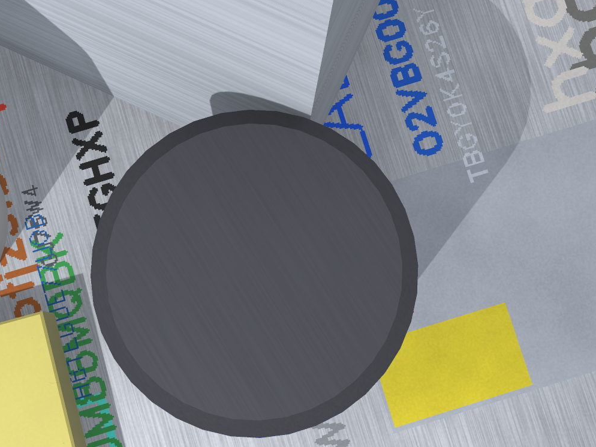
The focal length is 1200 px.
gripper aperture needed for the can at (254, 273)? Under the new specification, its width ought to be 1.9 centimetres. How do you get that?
Distance ≈ 27.0 cm
Edges: (108, 346), (400, 201)
Apparent span = sqrt((400 - 108)^2 + (346 - 201)^2) = 326 px
Real span = distance * apparent span / focal length = 27.0 * 326 / 1200 = 7.3 cm
